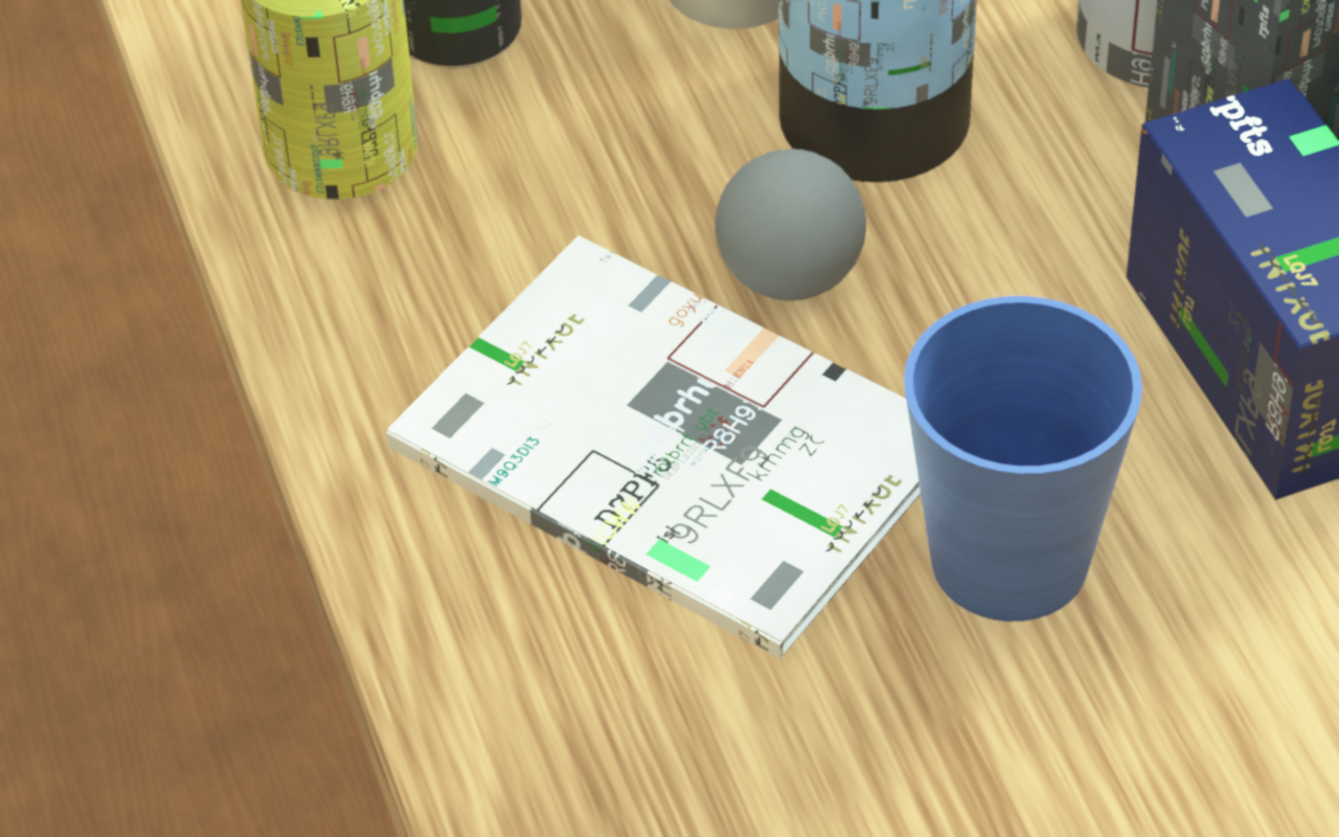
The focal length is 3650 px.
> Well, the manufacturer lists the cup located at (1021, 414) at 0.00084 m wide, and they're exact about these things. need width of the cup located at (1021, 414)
That 0.00084 m doesn't fit this picture. I'd estimate 0.07 m.
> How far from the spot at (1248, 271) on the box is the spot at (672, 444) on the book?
~0.22 m.
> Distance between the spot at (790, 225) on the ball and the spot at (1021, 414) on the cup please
~0.12 m.
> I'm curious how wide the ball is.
~0.06 m.
